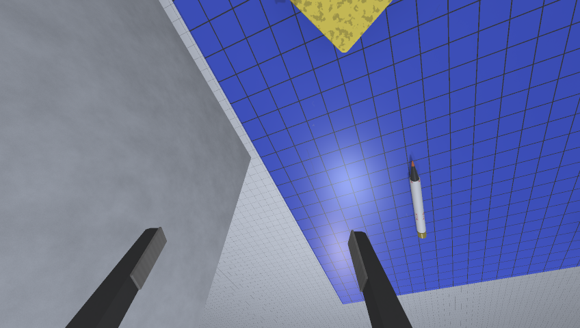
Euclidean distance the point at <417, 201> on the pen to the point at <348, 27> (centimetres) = 17
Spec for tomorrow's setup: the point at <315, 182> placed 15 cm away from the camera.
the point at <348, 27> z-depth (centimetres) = 13
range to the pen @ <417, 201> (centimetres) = 22
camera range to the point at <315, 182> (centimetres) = 22
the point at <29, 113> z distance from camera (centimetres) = 29
